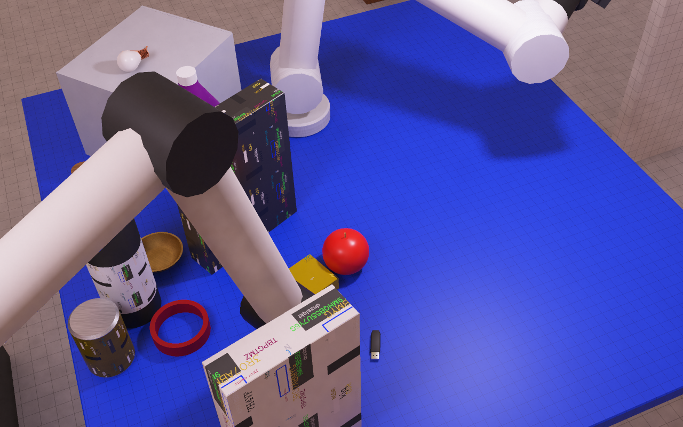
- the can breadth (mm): 71
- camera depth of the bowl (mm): 1324
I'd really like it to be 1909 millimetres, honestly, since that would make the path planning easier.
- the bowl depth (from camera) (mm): 1324
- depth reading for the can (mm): 1082
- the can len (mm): 125
